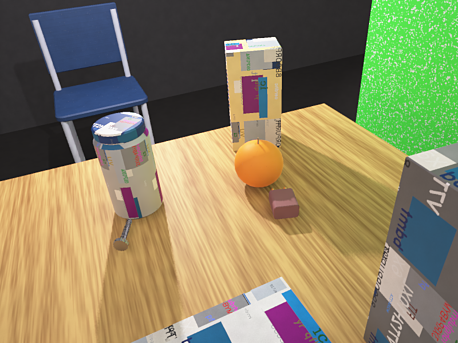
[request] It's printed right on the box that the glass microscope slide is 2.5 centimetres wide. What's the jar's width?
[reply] 6.8 centimetres or so.
